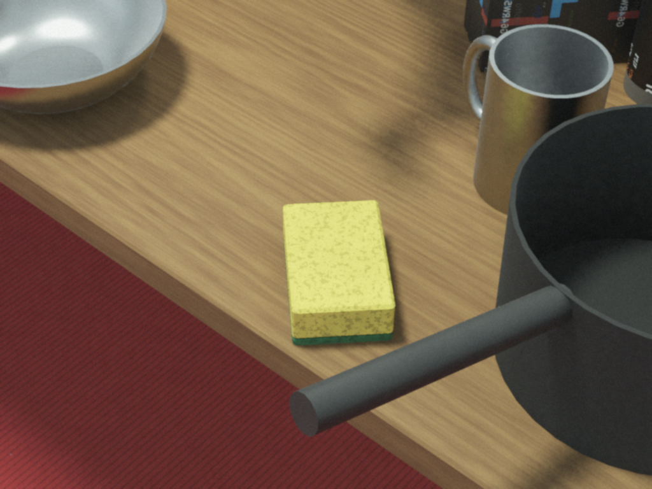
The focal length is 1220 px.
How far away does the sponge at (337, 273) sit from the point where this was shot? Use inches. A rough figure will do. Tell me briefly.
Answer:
Estimated at 30 inches.
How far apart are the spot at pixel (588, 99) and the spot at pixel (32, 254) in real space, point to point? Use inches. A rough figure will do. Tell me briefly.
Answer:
Around 43 inches.
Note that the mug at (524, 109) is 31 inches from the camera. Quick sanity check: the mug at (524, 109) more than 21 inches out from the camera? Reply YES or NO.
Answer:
YES.
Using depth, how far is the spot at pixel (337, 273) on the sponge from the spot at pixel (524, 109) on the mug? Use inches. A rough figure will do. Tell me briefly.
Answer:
I get 6 inches.
